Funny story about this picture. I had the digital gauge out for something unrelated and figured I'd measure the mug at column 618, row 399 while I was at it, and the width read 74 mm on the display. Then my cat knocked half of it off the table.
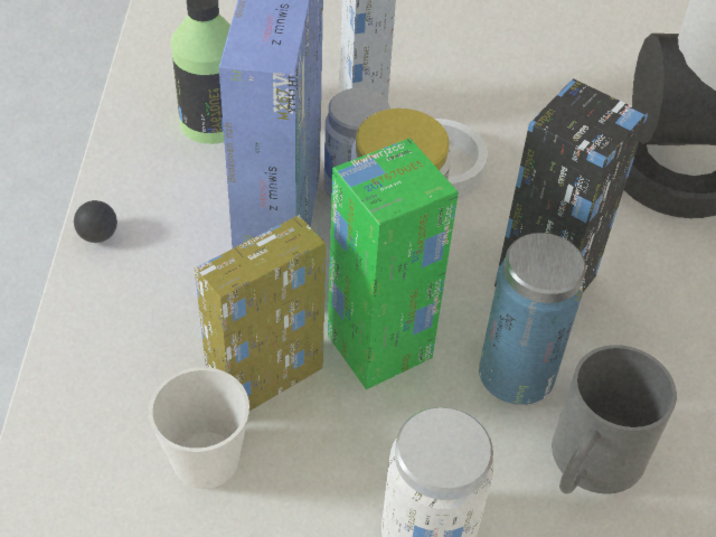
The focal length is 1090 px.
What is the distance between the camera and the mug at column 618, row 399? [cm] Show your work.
Physical size: about 7.4 cm (your figure)
Endpoints: (563, 408), (657, 440)
Size in the image = sqrt((657 - 563)^2 + (440 - 408)^2) = 99 px
Depth = focal length * physical size / size in the image = 1090 * 7.4 / 99 = 81.5 cm
